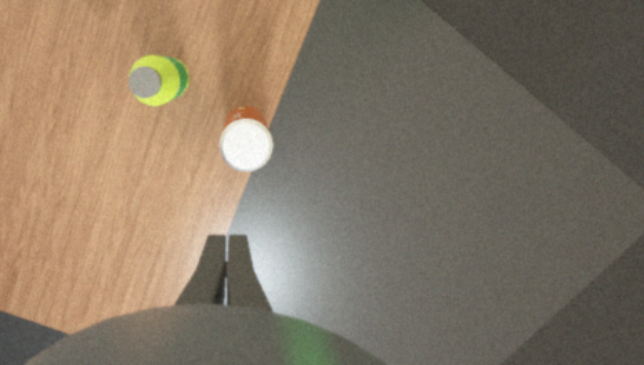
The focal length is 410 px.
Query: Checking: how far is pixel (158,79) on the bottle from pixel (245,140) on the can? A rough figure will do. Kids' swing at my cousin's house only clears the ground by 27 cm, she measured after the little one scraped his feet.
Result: 10 cm.
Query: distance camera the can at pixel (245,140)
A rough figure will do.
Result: 39 cm.
